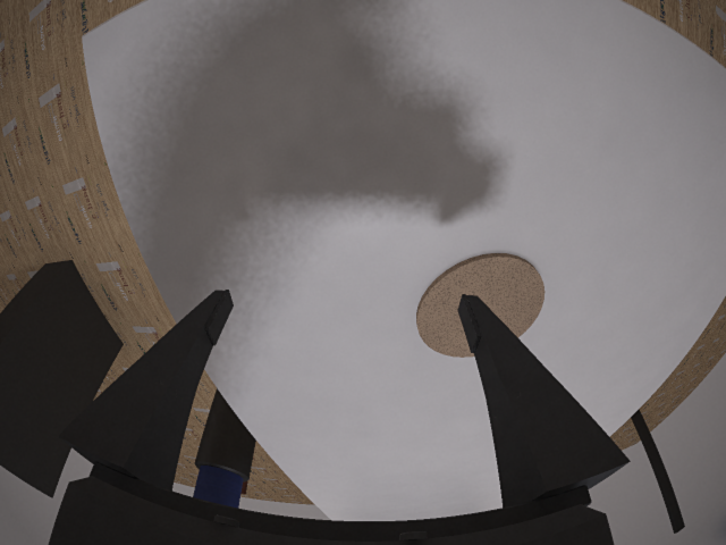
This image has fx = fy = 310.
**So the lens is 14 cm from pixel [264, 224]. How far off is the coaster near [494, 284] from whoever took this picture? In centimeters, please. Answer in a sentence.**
The coaster near [494, 284] has a depth from the camera of 15.8 cm.

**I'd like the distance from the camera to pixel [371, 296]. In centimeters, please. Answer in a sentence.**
The range from the camera to pixel [371, 296] is 16.7 cm.

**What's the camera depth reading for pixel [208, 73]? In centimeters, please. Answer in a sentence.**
The camera is separated from pixel [208, 73] by 9.7 cm.

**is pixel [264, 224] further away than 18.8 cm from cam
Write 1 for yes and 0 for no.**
0

